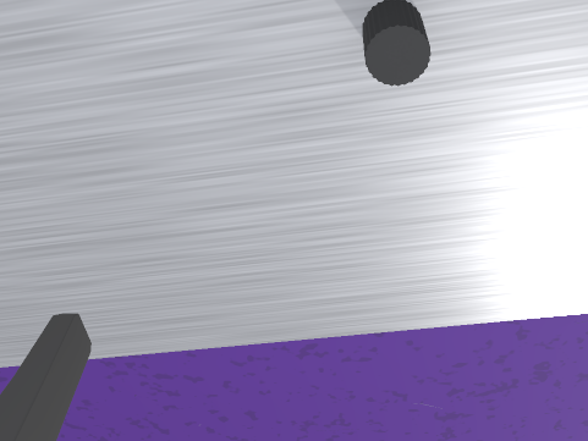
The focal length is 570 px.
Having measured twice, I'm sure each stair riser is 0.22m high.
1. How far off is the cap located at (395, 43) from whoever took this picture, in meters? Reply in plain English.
Along the camera's viewing axis, the cap located at (395, 43) is 0.144m out.
